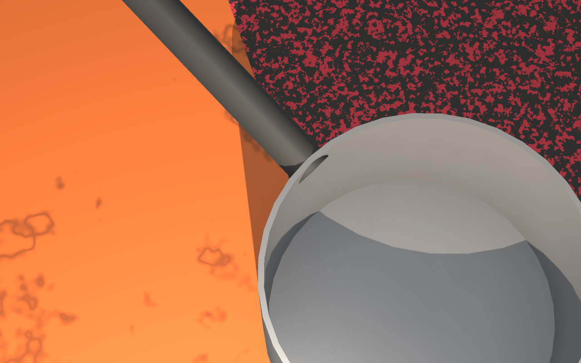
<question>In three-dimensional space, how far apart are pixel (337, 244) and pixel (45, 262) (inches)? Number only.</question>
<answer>6.5</answer>
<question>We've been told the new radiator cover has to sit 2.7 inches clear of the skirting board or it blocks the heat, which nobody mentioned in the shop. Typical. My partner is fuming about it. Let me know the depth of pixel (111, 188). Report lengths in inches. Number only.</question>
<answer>30</answer>
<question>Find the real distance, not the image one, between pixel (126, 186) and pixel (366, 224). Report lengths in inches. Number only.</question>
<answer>5.5</answer>
